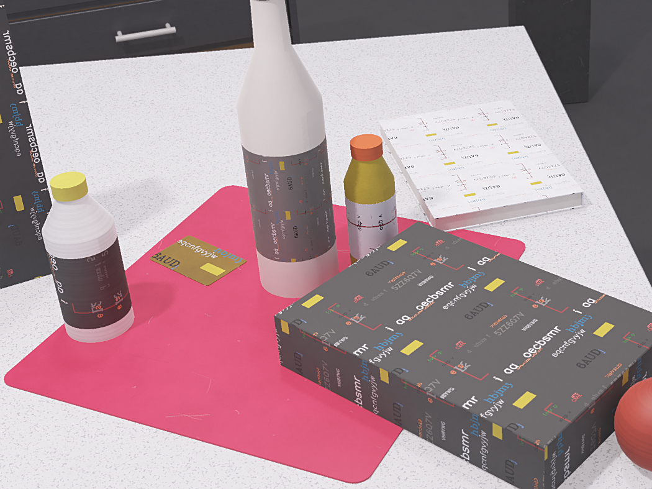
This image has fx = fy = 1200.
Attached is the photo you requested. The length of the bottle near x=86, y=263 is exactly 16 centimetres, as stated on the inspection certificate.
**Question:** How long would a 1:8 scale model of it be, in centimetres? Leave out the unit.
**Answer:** 2

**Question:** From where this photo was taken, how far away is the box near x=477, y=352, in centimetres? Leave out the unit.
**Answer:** 97.5

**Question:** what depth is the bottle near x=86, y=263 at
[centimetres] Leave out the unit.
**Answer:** 105.6

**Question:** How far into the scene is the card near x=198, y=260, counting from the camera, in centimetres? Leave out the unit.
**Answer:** 121.1

